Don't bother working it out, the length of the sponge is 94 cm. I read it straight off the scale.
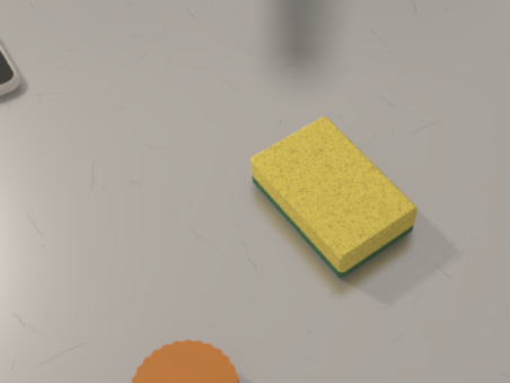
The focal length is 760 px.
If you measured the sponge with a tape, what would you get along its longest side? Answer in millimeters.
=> I think there's been a mix-up: it looks like 94 millimeters, not 94 cm.
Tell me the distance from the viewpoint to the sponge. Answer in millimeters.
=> It's roughly 466 millimeters from the lens.
